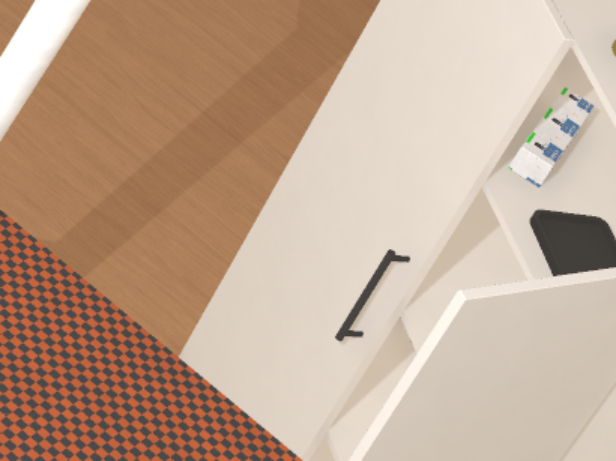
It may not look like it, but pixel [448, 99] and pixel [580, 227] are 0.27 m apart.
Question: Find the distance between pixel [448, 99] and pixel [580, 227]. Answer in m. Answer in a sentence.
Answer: It comes to 0.27 m.

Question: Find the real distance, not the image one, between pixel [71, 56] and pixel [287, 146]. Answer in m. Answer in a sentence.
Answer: I get 0.45 m.

